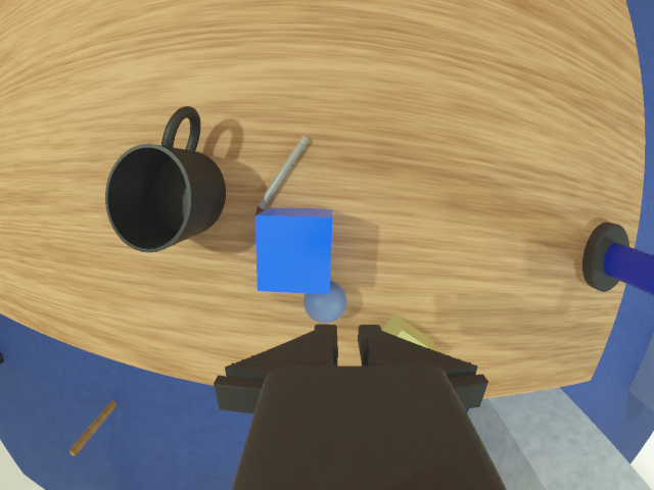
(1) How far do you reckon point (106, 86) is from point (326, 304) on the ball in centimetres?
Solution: Approximately 34.2 cm.
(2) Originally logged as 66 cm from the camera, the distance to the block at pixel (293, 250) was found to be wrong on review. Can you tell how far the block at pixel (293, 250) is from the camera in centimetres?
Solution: Looks like 22 cm.
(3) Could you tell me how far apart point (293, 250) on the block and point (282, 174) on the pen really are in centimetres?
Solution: 8.2 cm
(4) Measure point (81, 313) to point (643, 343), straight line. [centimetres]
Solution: I get 307.3 cm.
